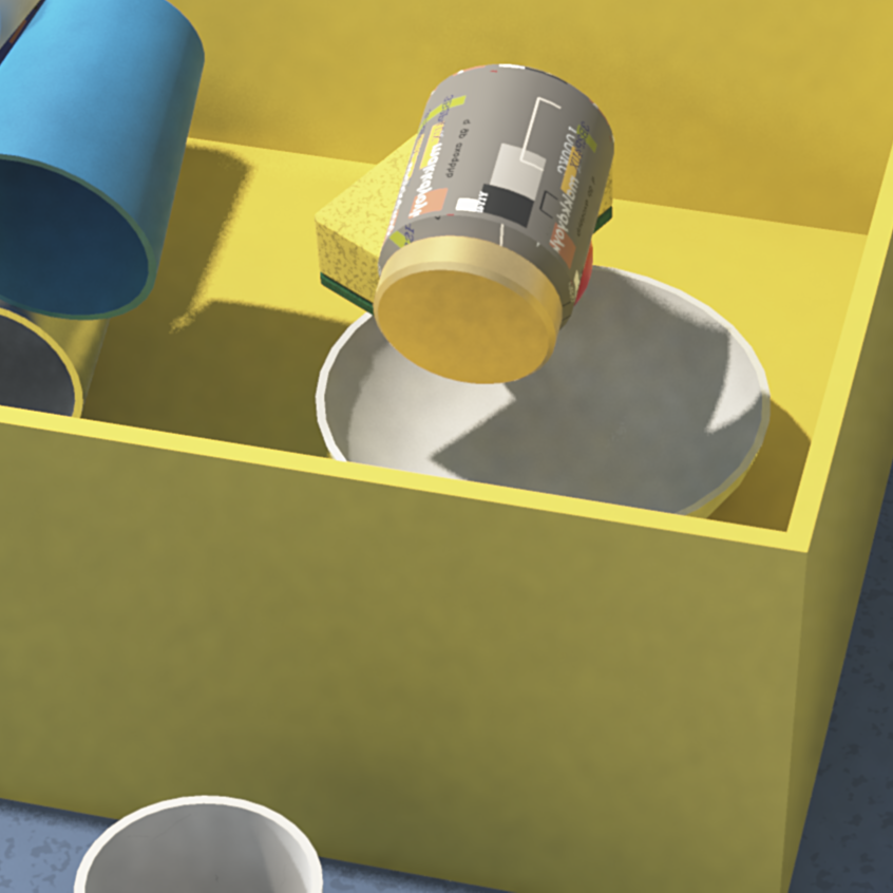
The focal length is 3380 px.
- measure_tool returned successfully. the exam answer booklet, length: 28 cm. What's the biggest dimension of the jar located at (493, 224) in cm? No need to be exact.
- around 11 cm
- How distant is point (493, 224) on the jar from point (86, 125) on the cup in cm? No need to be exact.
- around 17 cm
